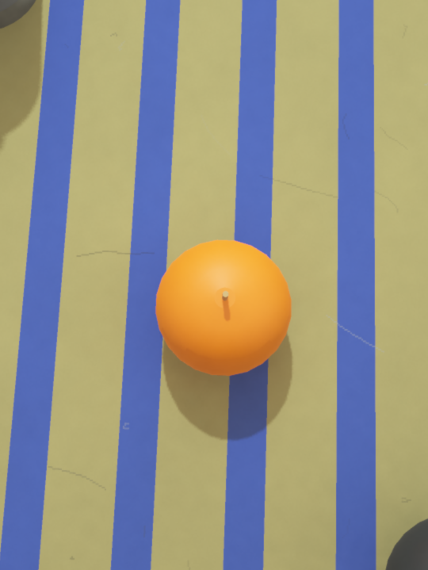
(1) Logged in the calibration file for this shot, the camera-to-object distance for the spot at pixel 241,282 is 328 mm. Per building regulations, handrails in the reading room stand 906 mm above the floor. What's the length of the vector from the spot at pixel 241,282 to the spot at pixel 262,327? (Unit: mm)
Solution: 21 mm
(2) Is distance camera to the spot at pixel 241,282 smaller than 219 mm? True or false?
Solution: False
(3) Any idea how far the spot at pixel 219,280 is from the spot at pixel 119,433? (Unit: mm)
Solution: 97 mm
